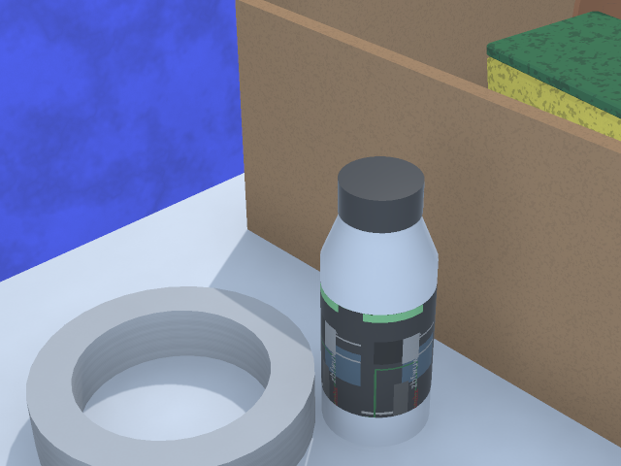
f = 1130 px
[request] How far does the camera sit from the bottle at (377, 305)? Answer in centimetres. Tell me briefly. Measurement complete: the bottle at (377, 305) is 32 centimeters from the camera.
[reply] The distance between the lens and the bottle at (377, 305) is 32 centimeters.
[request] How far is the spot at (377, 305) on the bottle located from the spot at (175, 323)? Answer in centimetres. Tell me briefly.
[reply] The spot at (377, 305) on the bottle and the spot at (175, 323) are 8.9 centimeters apart.
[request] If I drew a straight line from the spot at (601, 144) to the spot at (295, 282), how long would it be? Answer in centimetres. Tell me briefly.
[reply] A string stretched from the spot at (601, 144) to the spot at (295, 282) would measure 14.9 centimeters.
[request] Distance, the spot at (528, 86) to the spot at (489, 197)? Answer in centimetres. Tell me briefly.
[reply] The spot at (528, 86) and the spot at (489, 197) are 10 centimeters apart.
